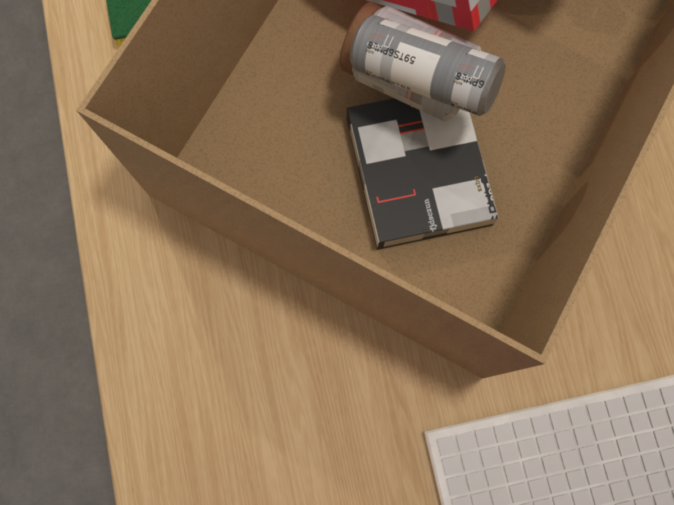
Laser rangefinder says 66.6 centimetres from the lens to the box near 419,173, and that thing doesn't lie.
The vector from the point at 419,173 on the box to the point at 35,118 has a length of 113.2 centimetres.
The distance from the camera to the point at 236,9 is 65.3 centimetres.
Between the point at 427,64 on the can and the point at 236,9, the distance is 20.2 centimetres.
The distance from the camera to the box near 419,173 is 66.6 centimetres.
